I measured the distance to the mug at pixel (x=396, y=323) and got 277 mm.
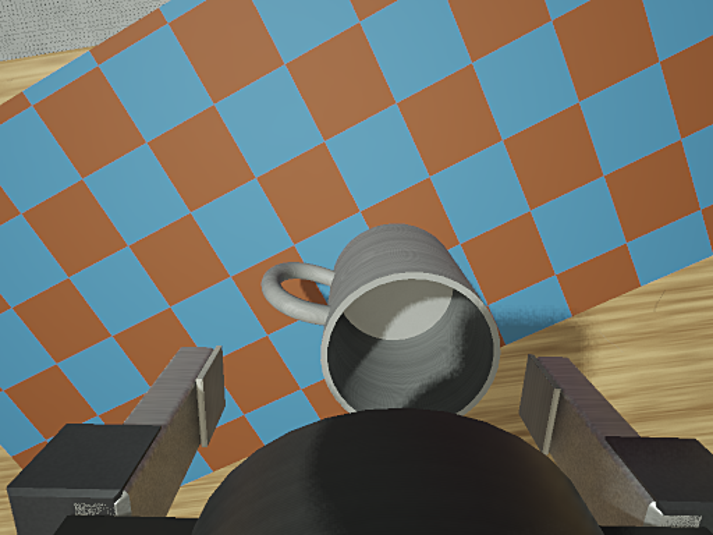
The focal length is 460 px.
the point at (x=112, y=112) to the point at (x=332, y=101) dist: 117 mm
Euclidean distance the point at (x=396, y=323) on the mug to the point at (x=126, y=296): 163 mm
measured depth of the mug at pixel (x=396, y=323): 277 mm
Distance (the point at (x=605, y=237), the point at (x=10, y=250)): 344 mm
